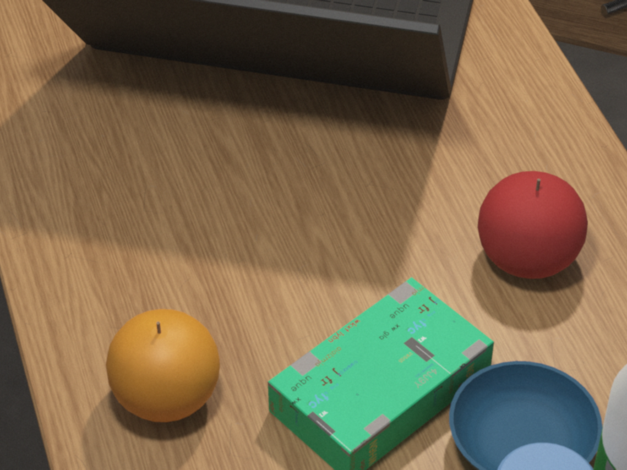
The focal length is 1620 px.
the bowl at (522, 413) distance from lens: 113.2 cm
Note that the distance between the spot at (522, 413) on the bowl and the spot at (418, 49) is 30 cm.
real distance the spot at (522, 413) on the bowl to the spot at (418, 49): 30 cm
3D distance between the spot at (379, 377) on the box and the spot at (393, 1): 46 cm
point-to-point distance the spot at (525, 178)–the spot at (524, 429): 20.2 cm
